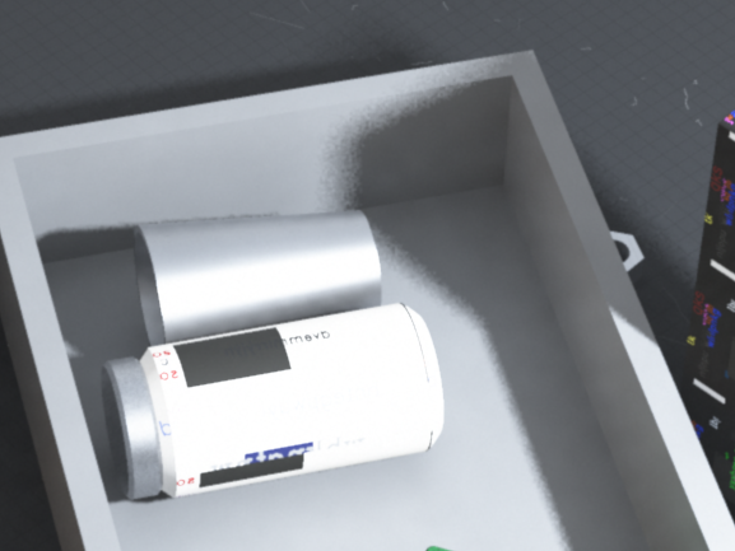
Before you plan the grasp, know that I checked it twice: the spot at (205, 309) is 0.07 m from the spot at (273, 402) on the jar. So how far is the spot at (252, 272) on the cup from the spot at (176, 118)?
approx. 0.09 m

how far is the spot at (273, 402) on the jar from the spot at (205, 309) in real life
0.07 m

